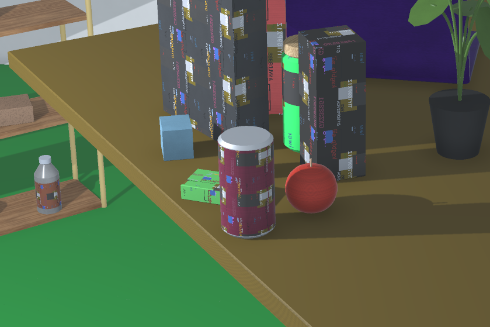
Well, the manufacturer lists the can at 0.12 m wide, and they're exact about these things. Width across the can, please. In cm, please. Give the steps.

Physical size ≈ 12.0 cm (your figure)
Answer: 12.0 cm
